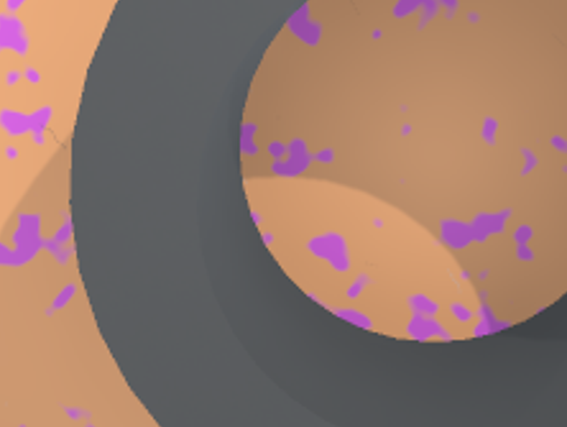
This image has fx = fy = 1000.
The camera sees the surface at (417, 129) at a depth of 0.189 meters.
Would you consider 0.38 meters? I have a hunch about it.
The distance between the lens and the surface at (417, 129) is 0.189 meters.
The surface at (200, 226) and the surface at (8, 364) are 0.078 meters apart.
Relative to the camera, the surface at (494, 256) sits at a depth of 0.193 meters.
